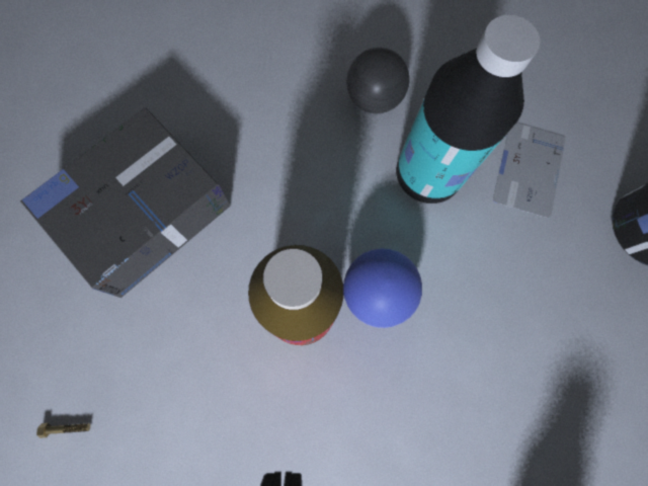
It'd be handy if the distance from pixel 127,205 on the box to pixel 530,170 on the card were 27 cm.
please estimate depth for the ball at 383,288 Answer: 31.9 cm
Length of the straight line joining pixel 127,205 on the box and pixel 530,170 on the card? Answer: 35.3 cm
